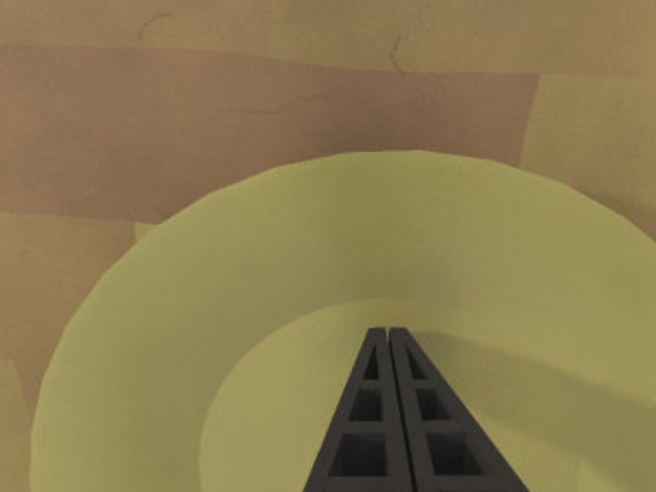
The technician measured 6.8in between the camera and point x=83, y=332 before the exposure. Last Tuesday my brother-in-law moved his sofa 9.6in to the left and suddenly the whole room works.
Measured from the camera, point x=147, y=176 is 7in away.
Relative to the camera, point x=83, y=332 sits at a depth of 6.8in.
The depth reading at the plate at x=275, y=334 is 7.3in.
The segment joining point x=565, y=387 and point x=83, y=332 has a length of 6.2in.
